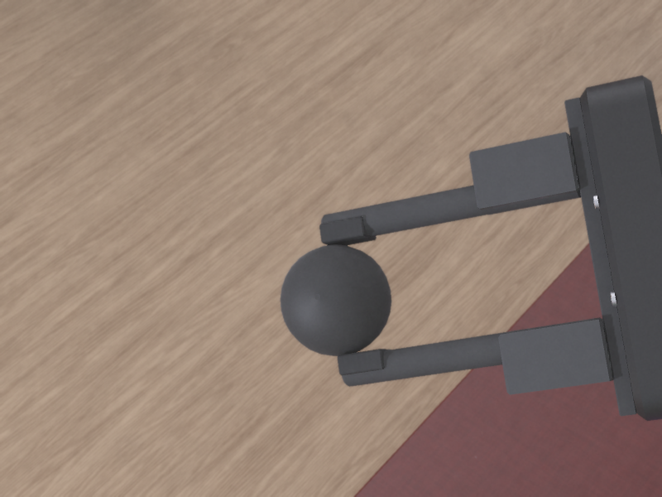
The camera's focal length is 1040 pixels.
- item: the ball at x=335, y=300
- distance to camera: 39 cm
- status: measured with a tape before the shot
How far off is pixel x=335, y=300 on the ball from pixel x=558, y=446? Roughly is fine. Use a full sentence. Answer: The direct distance between pixel x=335, y=300 on the ball and pixel x=558, y=446 works out to 35 cm.
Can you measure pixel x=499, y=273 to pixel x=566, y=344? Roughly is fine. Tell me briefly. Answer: The distance from pixel x=499, y=273 to pixel x=566, y=344 is 138 cm.
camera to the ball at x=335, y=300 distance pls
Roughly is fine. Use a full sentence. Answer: The ball at x=335, y=300 has a depth from the camera of 39 cm.
